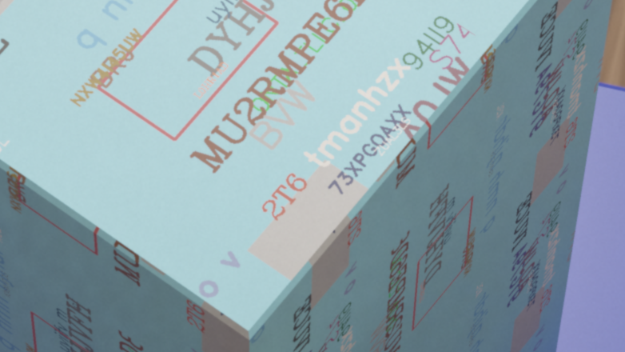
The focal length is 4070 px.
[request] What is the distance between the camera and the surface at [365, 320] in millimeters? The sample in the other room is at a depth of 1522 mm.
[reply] About 633 mm.
